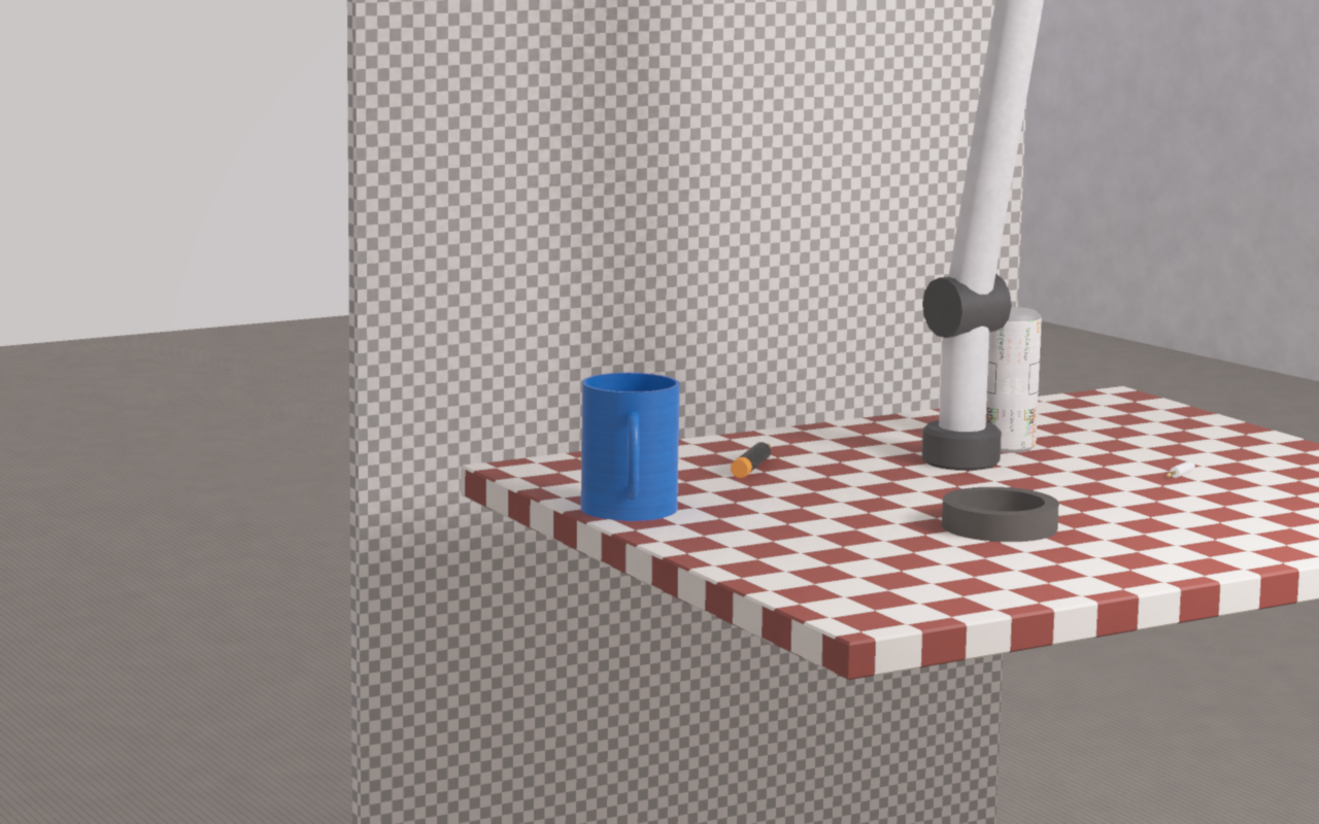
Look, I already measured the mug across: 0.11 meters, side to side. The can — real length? Roughly 0.18 meters
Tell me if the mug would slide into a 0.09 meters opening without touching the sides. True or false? False
